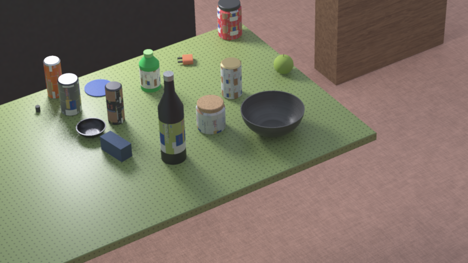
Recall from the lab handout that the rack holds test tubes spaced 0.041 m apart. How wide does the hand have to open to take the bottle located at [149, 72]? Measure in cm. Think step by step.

Depth ≈ 413.3 cm
Edge pixels: (139, 71), (159, 70)
Size in pixels = √((159 − 139)² + (71 − 70)²) = 20 px
Focal length ≈ 1300 px
Actual size = depth × size in pixels ÷ focal length = 413.3 × 20 ÷ 1300 = 6.4 cm
